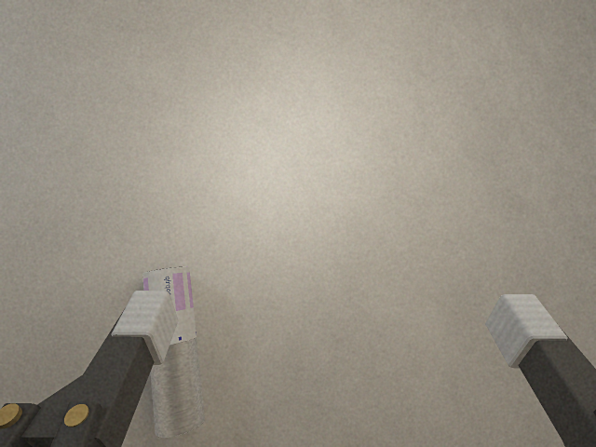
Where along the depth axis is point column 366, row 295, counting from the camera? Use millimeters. 212 mm
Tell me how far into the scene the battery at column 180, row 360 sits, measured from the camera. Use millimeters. 141 mm
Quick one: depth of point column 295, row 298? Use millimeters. 191 mm
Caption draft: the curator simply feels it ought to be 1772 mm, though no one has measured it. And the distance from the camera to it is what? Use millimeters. 191 mm
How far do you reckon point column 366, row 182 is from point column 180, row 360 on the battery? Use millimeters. 163 mm
